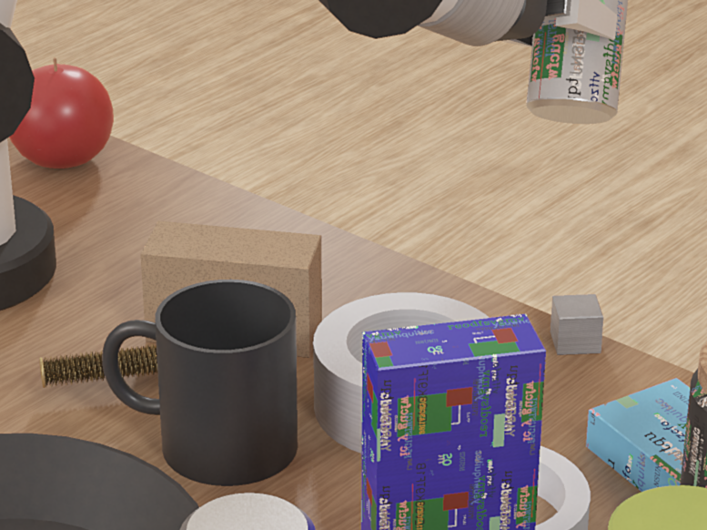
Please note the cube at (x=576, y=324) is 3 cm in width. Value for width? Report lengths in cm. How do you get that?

Physical span = 3.0 cm (your figure)
There's nothing to calculate: the width is 3.0 cm.
